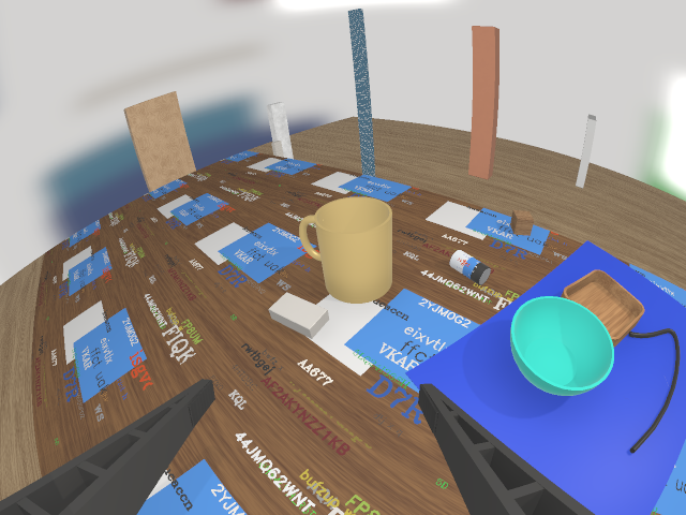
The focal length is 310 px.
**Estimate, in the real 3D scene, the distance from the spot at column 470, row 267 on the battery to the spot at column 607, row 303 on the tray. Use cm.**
20.5 cm

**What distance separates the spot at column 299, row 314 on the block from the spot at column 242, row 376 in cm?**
9.1 cm

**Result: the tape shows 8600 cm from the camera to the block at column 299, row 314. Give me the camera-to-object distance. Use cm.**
It looks closer to 32.9 cm, so I'd double-check that 8600 cm.

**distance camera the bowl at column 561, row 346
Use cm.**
26.1 cm

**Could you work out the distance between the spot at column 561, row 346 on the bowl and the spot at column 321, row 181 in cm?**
57.3 cm

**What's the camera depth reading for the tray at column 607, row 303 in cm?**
29.3 cm

